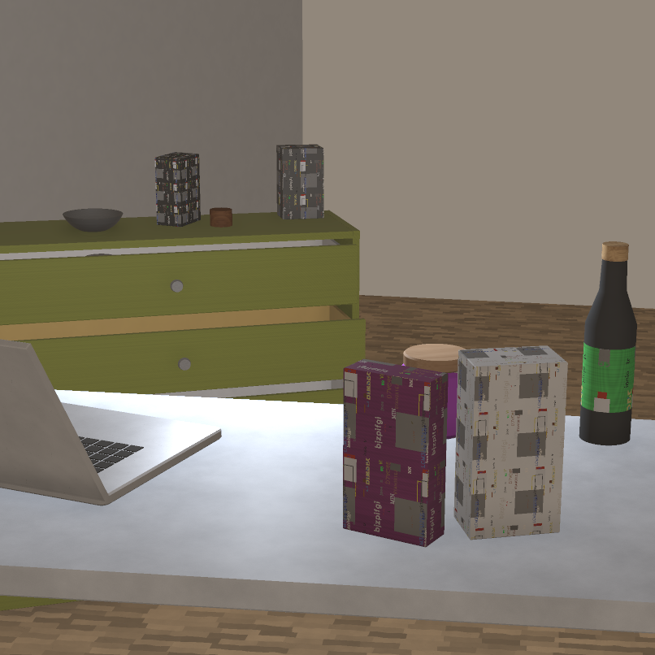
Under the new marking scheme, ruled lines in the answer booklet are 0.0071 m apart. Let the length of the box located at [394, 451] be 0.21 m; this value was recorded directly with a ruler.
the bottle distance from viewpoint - 2.08 m
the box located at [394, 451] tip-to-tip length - 0.21 m
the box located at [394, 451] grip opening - 0.12 m
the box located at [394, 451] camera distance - 1.73 m
